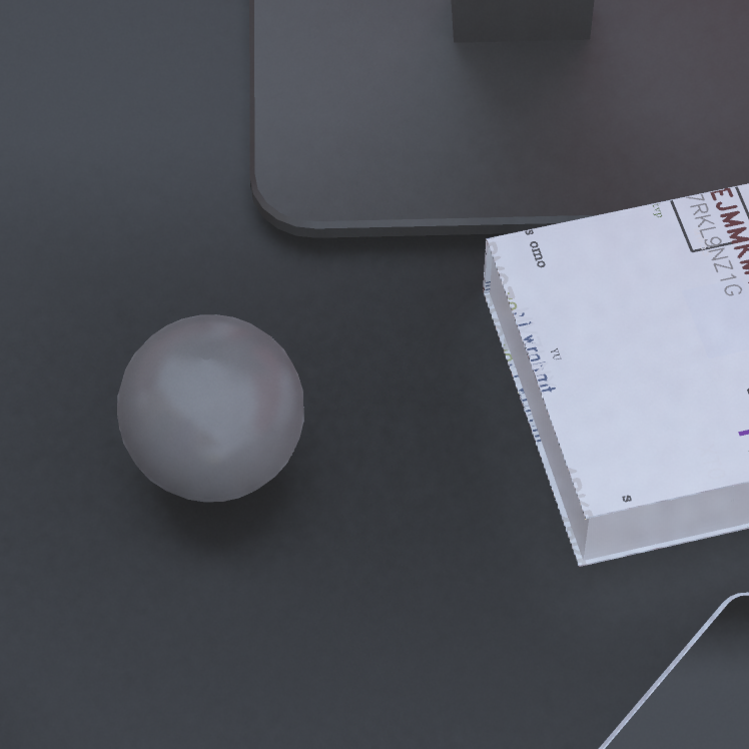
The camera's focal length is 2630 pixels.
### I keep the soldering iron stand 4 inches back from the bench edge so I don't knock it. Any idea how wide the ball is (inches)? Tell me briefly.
The ball measures 2.6 inches across.

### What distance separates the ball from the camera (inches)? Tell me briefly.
The depth of the ball is 35.6 inches.

